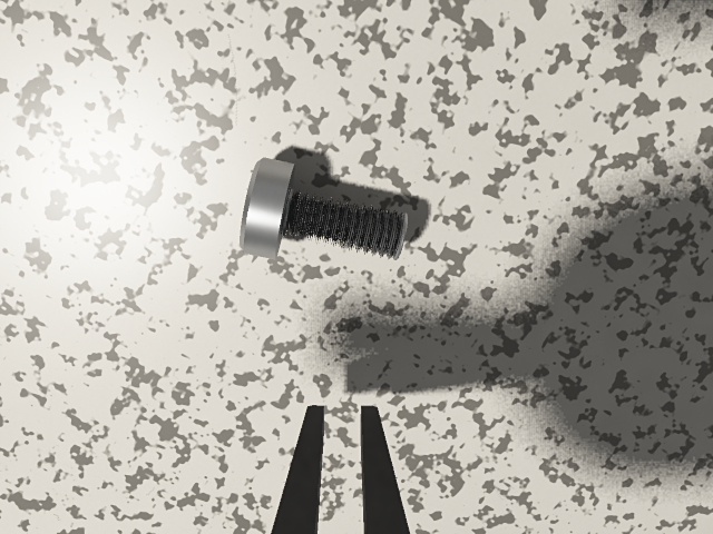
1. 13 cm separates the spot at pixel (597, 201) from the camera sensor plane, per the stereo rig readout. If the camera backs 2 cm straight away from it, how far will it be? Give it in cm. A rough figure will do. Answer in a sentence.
That would be 15 cm.
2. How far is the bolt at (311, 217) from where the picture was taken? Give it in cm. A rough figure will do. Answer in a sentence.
The camera is 12 cm from the bolt at (311, 217).
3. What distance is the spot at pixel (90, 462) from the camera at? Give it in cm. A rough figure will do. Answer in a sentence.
That's 14 cm.
